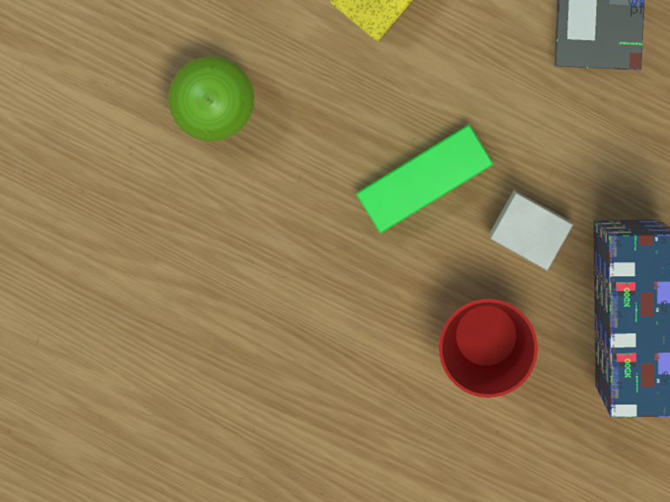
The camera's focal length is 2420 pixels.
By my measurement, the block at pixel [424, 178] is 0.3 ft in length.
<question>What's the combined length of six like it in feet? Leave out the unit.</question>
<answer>1.8</answer>
